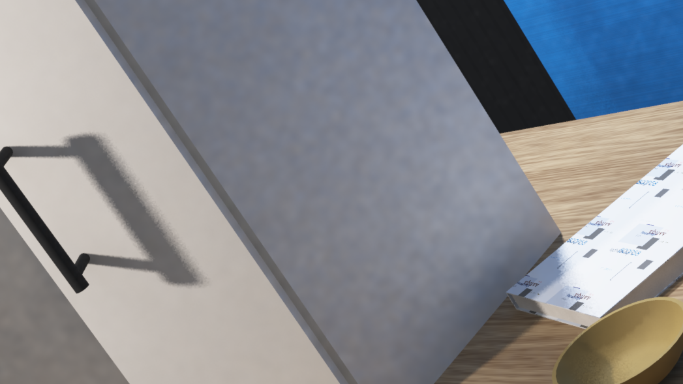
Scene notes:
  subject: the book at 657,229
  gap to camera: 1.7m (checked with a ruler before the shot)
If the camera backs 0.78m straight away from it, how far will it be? It works out to 2.48m.
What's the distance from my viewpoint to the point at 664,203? The depth is 1.744m.
